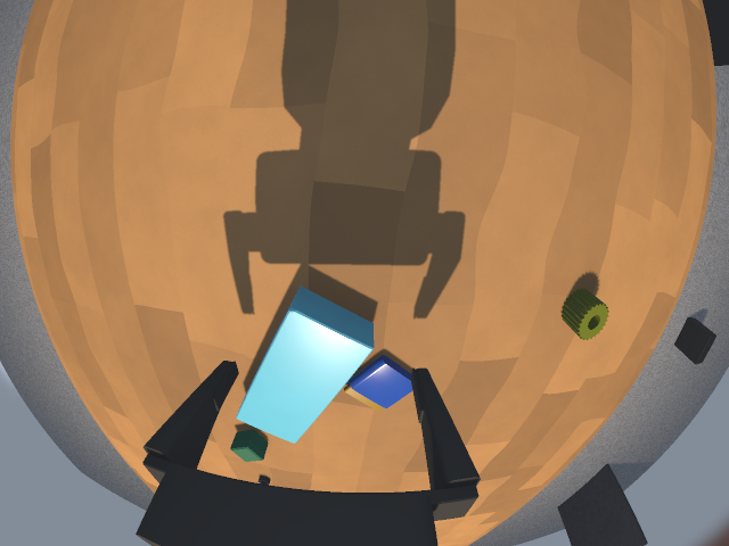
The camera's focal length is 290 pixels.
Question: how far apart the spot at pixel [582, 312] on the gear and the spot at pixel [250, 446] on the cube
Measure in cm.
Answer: Approx. 27.4cm

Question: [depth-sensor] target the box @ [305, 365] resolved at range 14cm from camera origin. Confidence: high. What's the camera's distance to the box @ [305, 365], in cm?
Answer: 14cm

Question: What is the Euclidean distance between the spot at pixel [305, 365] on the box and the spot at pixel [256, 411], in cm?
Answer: Approx. 5.6cm

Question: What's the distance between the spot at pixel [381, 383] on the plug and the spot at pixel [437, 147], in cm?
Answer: Approx. 13.4cm

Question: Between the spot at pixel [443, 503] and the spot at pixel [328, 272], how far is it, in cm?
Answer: Approx. 11.4cm

